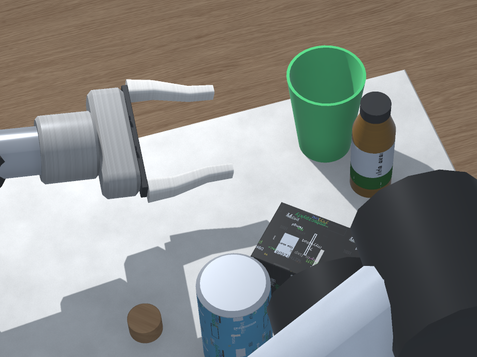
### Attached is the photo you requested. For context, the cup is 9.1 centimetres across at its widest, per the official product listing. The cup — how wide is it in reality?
9.1 centimetres

